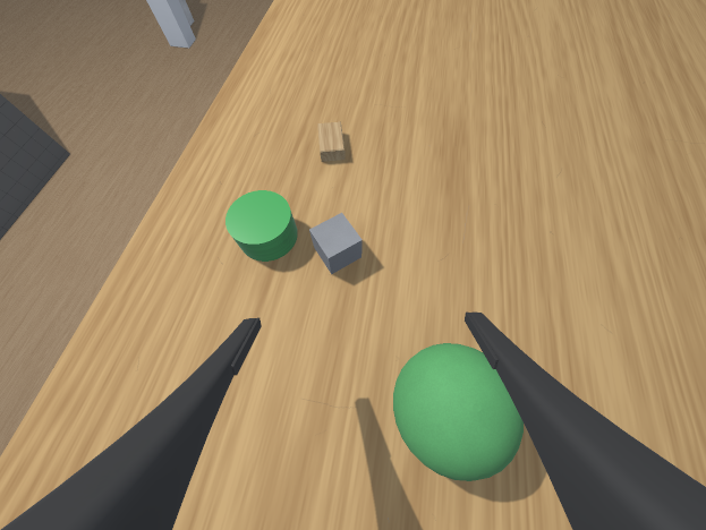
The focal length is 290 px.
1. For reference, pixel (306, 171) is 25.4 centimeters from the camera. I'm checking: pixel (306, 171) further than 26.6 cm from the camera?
No.
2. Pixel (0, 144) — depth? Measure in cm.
Roughly 97.4 cm.
